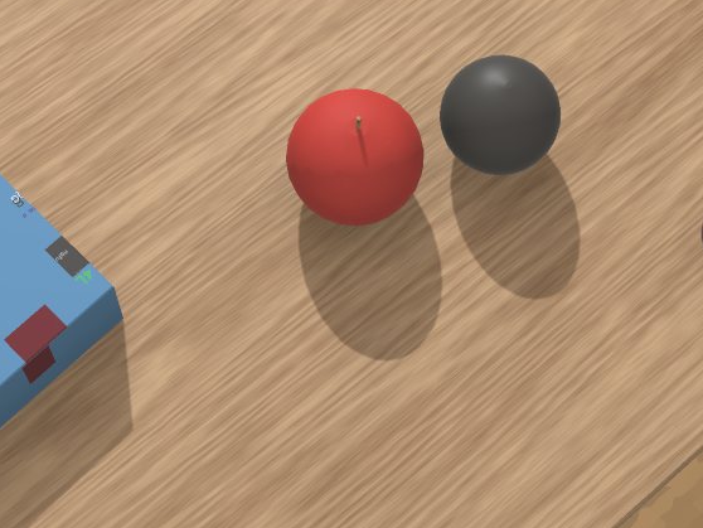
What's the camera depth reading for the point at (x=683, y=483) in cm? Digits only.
154.7
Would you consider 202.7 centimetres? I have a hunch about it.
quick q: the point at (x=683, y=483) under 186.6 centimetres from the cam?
yes
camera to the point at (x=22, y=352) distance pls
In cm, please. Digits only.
70.4
